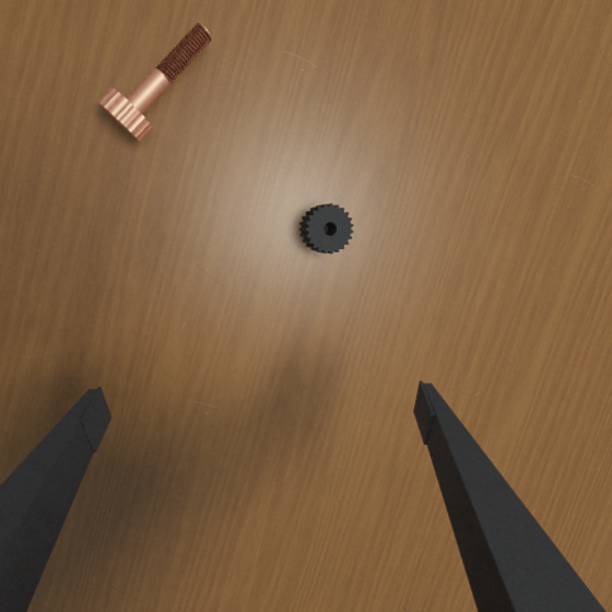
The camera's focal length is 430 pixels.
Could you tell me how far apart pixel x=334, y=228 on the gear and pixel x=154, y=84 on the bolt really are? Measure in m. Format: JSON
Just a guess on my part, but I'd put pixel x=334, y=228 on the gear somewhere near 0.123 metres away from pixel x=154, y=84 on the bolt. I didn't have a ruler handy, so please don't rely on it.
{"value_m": 0.091}
